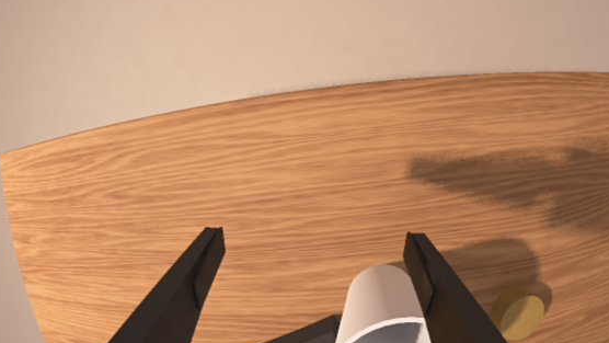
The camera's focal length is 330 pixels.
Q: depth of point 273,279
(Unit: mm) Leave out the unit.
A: 275
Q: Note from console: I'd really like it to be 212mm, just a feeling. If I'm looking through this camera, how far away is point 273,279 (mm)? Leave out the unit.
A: 275
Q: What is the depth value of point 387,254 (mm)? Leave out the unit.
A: 262
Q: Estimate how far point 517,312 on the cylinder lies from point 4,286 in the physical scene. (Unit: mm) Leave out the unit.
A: 2447
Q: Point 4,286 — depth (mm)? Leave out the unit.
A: 1387
